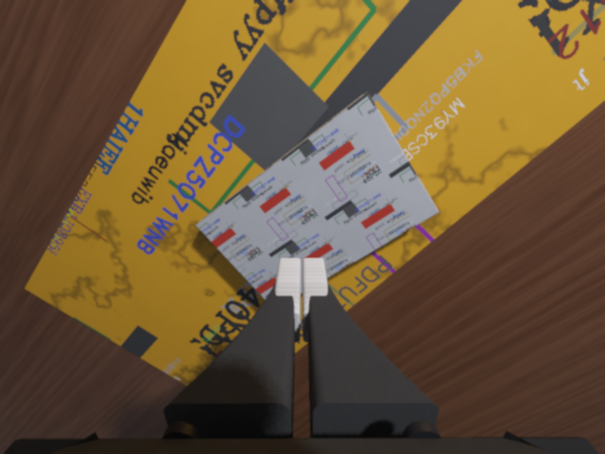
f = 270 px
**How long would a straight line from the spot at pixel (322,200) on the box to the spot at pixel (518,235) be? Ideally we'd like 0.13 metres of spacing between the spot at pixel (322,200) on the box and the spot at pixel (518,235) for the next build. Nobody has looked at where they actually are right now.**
0.16 metres

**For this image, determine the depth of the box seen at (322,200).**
0.18 metres

